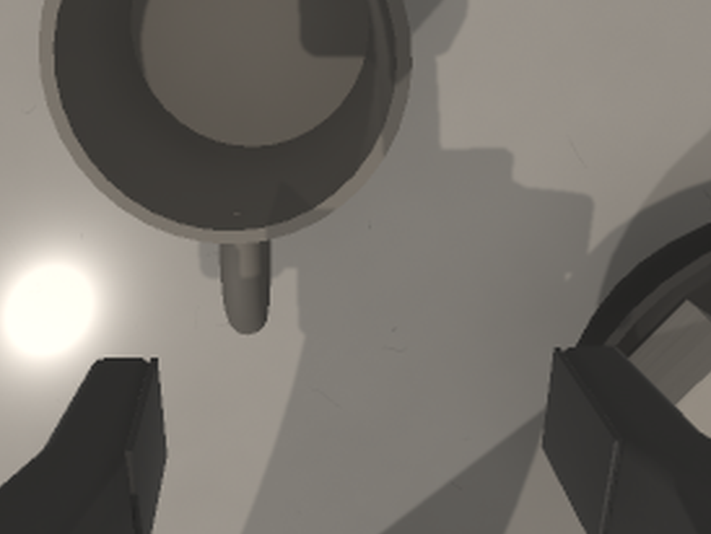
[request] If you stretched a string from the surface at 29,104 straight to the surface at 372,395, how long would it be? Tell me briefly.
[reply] Around 14.8 cm.
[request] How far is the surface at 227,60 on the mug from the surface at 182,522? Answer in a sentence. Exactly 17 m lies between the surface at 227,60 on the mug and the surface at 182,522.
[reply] About 17.4 cm, going by the photo. Is 17 m a typo?
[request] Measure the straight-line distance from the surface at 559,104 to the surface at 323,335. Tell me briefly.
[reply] Around 10.4 cm.
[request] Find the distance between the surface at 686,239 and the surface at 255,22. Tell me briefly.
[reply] ~13.1 cm
